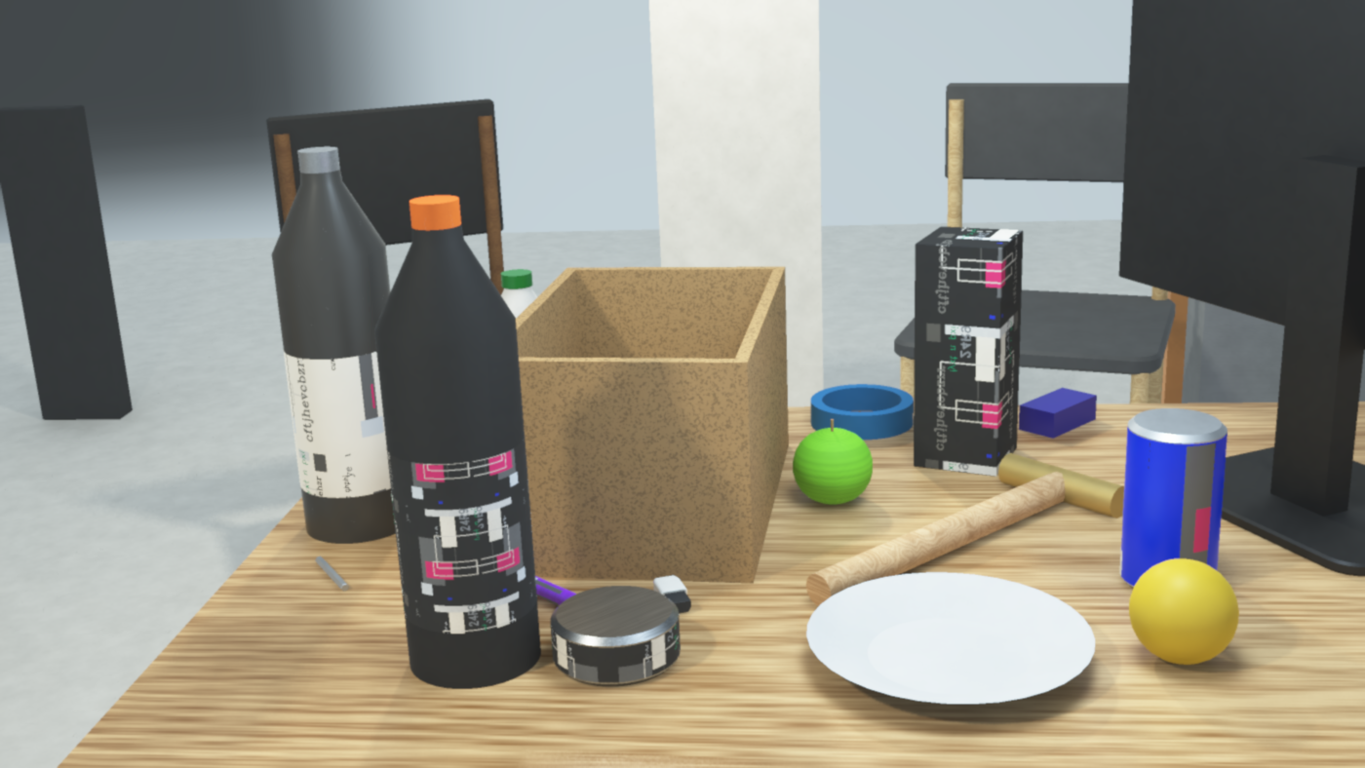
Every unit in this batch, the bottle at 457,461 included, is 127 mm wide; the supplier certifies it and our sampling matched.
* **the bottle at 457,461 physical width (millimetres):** 127
